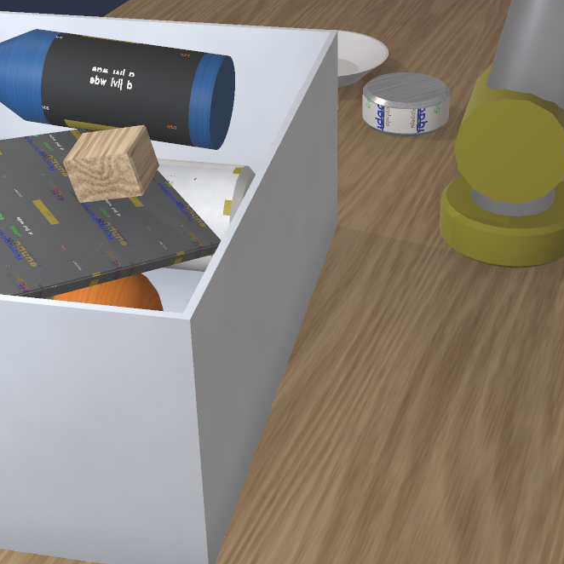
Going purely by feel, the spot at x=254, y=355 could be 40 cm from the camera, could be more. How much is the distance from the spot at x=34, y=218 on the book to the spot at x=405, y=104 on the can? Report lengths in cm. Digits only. 46.3
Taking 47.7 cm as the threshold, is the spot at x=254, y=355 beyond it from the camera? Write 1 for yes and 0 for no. 1
